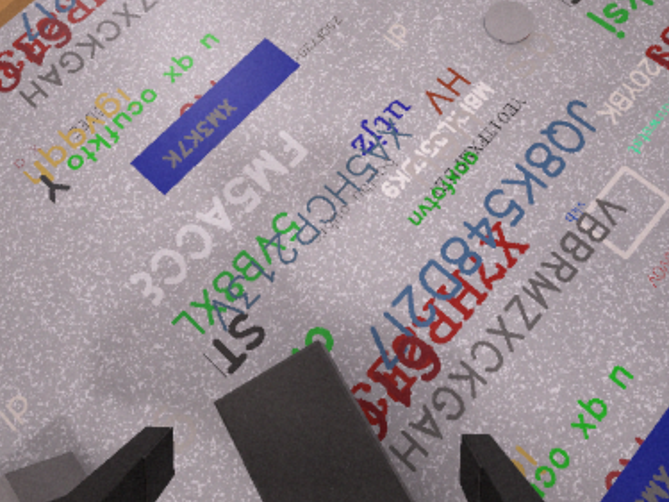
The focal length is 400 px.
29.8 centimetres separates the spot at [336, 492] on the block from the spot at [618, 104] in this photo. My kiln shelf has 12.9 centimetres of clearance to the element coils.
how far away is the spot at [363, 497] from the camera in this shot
Roughly 16.9 centimetres.
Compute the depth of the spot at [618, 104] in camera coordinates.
Roughly 27.4 centimetres.
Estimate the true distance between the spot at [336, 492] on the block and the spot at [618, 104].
29.8 centimetres.
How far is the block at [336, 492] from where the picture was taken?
Roughly 17 centimetres.
